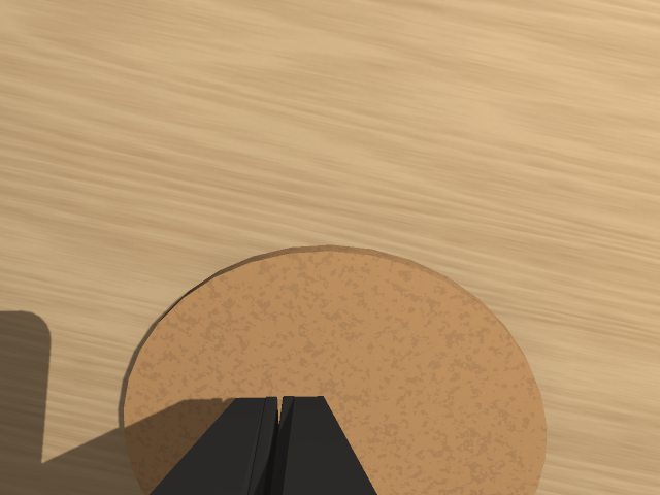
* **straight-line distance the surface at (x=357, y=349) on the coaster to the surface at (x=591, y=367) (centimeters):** 6
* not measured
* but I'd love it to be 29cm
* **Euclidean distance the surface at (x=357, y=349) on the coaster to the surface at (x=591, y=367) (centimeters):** 6
